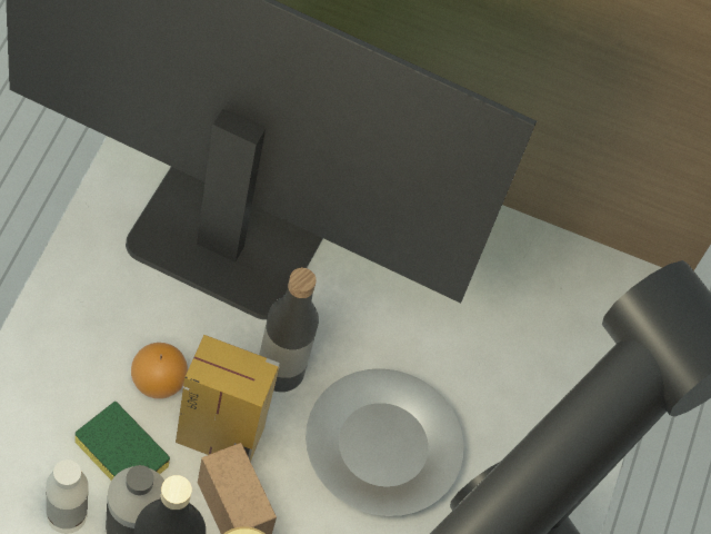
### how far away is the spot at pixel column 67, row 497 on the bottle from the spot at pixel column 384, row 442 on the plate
It comes to 0.41 m.

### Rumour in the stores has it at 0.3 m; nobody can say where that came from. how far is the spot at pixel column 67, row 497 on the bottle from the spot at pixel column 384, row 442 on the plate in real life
About 0.41 m apart.

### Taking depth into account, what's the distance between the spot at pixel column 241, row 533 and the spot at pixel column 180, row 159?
I'd say 0.48 m.

